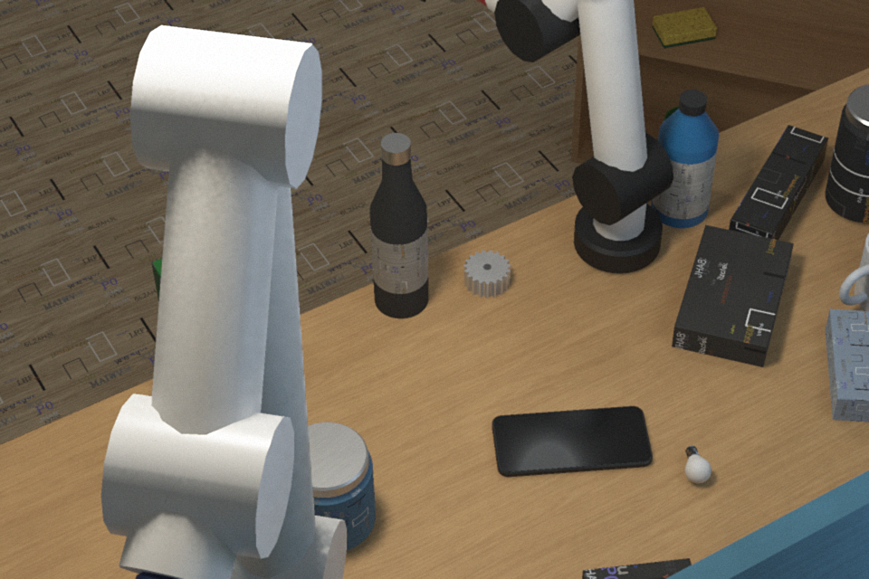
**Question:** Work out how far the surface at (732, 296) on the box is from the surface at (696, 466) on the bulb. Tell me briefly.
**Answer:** Estimated: 0.23 m.

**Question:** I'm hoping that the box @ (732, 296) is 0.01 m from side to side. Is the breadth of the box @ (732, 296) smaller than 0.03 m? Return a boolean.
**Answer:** False

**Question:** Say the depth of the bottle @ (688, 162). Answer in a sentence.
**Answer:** The camera is 1.93 m from the bottle @ (688, 162).

